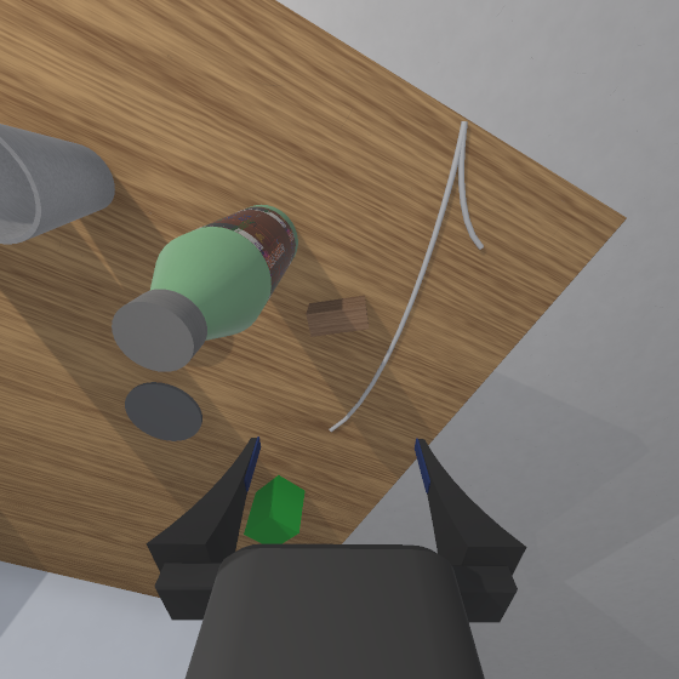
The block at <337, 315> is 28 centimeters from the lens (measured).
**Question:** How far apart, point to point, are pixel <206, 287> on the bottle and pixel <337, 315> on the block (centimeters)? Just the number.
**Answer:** 16

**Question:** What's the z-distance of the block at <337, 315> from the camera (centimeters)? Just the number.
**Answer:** 28

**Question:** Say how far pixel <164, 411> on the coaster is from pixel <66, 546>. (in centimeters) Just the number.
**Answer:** 40

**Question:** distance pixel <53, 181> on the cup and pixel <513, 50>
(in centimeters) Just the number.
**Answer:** 106

